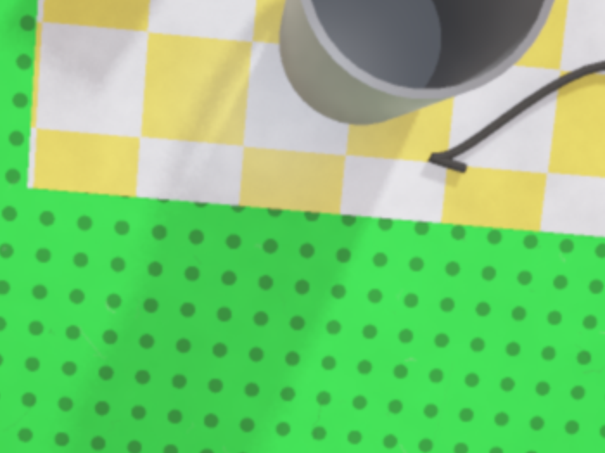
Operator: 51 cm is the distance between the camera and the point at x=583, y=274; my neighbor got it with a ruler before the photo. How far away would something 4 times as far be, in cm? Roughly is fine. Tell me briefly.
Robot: That comes to 204 cm.
